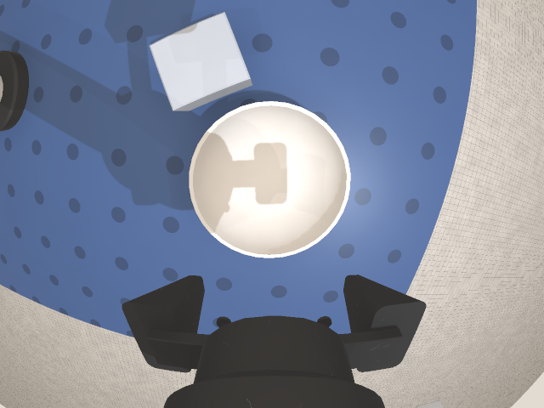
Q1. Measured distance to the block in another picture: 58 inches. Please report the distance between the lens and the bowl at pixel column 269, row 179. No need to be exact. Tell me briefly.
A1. The camera sees the bowl at pixel column 269, row 179 at a depth of 9 inches.

